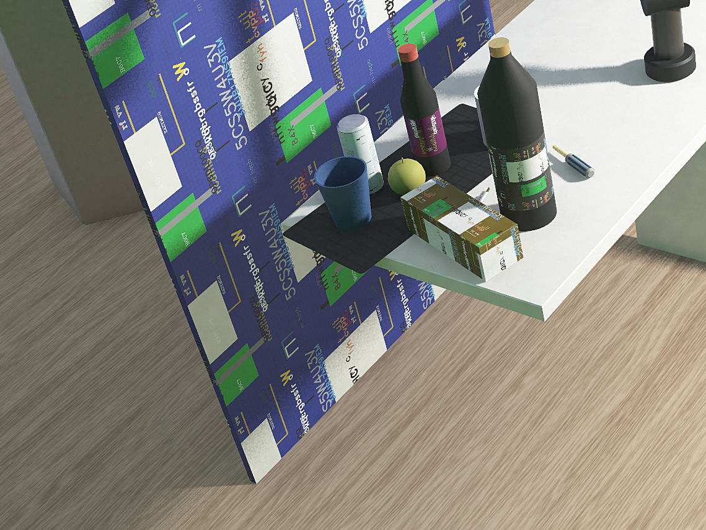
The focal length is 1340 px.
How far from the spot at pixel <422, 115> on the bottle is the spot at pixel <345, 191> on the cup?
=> 0.19 meters
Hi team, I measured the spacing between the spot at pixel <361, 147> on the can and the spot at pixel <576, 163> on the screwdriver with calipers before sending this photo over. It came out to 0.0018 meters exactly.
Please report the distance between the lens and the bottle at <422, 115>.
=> 2.18 meters
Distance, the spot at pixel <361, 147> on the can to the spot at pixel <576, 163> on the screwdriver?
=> 0.0018 meters can't be right. It looks like about 0.35 meters.
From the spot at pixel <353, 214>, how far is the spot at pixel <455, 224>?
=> 0.21 meters
